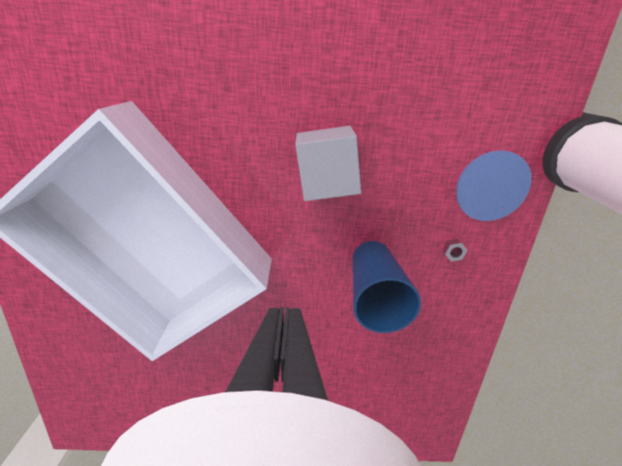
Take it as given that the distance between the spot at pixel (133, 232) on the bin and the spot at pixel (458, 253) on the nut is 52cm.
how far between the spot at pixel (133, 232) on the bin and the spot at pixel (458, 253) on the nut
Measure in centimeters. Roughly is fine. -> 52cm
